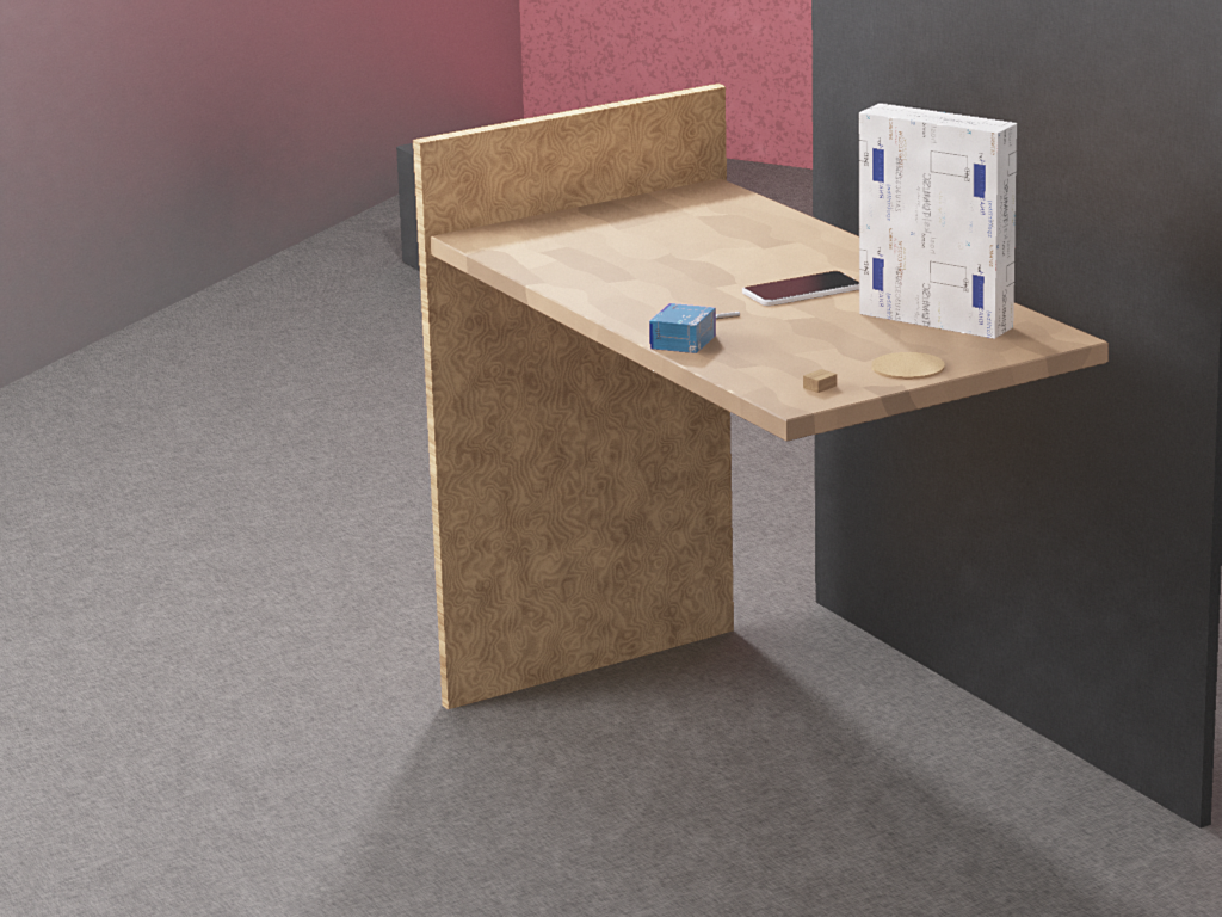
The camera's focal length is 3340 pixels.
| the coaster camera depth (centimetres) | 437 |
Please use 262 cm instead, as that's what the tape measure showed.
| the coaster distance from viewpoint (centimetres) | 262 |
